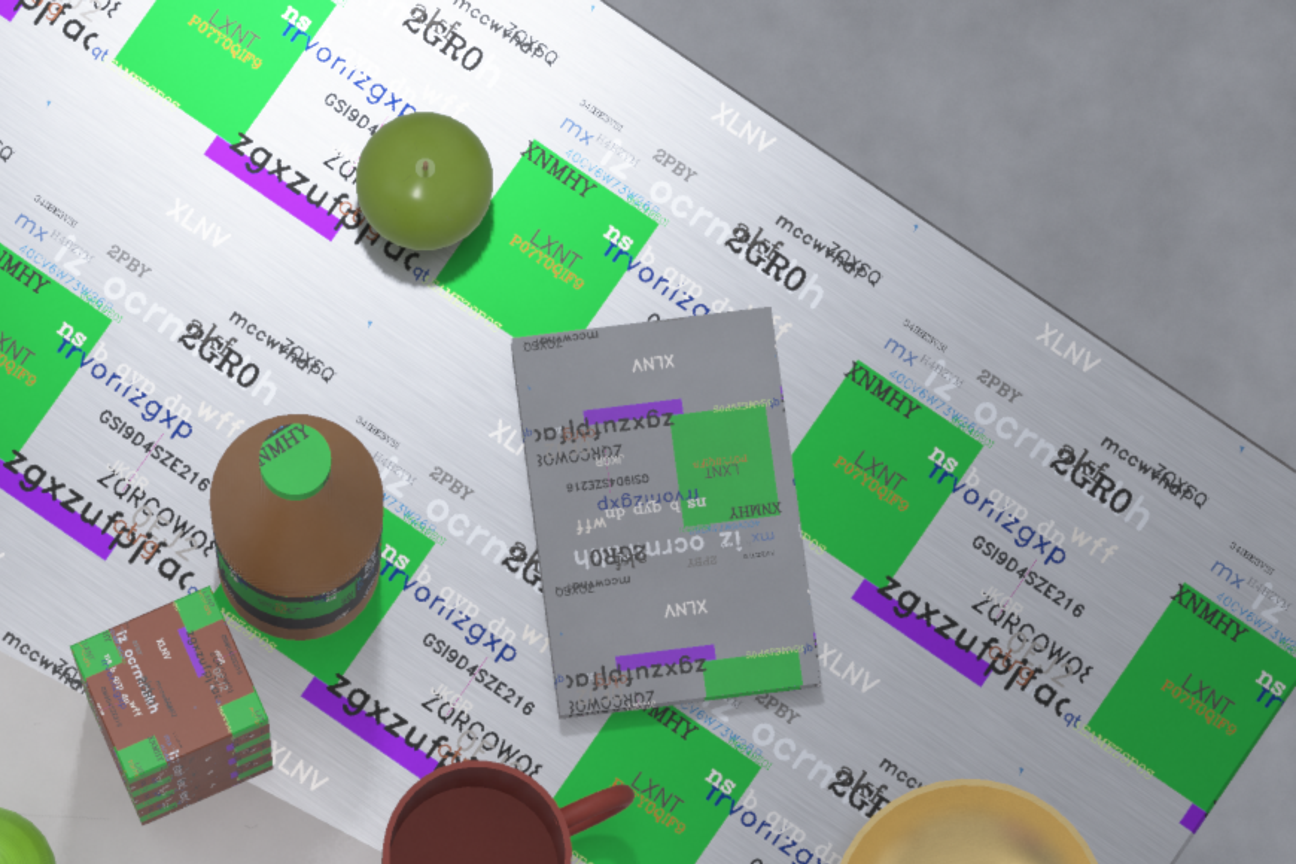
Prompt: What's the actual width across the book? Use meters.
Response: The true width of the book is 0.12 m.

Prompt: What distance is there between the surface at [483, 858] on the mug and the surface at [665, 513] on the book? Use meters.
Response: Between the surface at [483, 858] on the mug and the surface at [665, 513] on the book, the distance is 0.18 m.

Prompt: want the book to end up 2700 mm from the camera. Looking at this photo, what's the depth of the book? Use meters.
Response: Measured from the camera, the book is 2.9 m away.

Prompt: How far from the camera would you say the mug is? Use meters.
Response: The range from the camera to the mug is 2.89 m.

